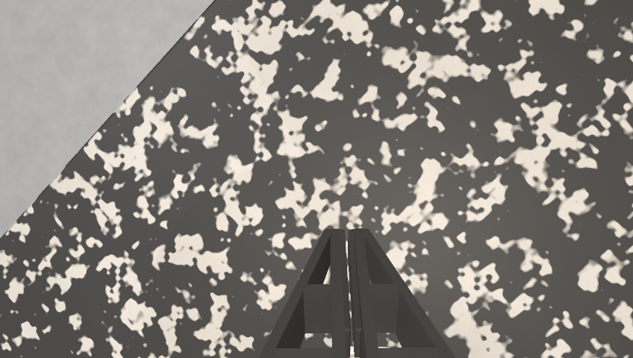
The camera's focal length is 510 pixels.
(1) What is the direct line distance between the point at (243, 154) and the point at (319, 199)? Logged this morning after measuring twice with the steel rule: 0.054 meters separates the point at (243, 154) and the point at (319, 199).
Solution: 0.054 meters, going by the figure you gave.
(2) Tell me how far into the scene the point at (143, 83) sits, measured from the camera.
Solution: 0.317 meters.
